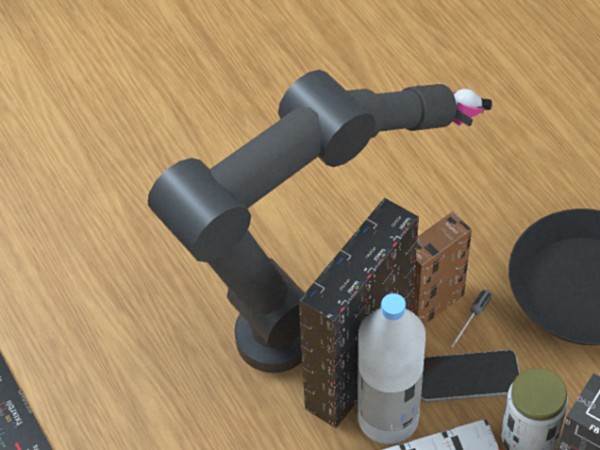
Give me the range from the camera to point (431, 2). Roughly 2.6m from the viewpoint.
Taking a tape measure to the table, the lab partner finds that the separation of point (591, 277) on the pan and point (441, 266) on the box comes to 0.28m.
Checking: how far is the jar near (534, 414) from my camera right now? The camera is 1.99m from the jar near (534, 414).
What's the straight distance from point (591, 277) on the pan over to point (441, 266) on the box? You said it's 0.28m.
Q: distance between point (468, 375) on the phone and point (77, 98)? 0.82m
